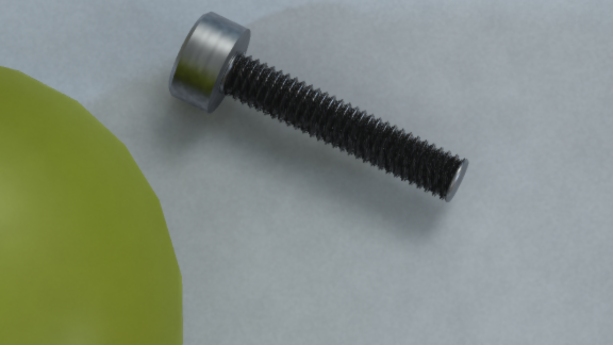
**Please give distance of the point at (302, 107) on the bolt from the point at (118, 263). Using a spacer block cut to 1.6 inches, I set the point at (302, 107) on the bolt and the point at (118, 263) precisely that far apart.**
1.6 inches.

